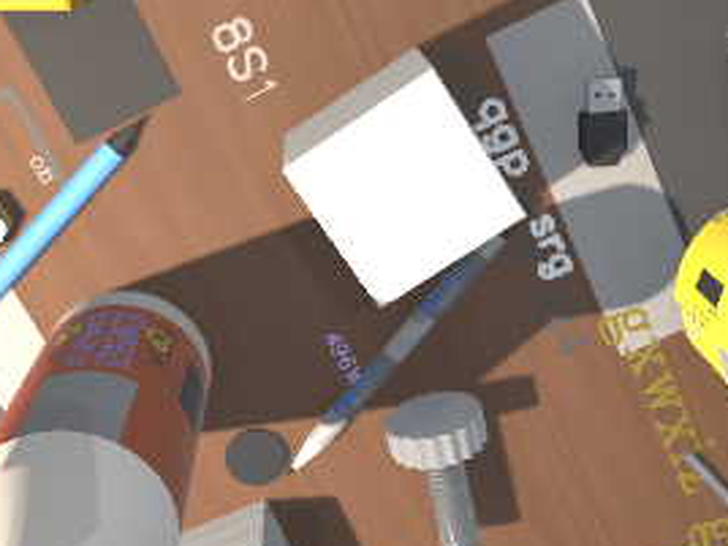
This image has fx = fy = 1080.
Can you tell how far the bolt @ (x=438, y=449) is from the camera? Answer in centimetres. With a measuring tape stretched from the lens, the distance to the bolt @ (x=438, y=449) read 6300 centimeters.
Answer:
Roughly 40 centimeters. The 6300 centimeters figure must have the wrong number or unit.
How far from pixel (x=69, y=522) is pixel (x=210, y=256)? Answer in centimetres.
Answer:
Just about 15.5 centimeters.
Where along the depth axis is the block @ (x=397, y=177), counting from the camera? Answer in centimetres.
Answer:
Maybe 34.6 centimeters.
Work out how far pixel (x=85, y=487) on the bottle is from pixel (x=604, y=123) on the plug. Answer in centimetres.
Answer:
Roughly 22.4 centimeters in a straight line.
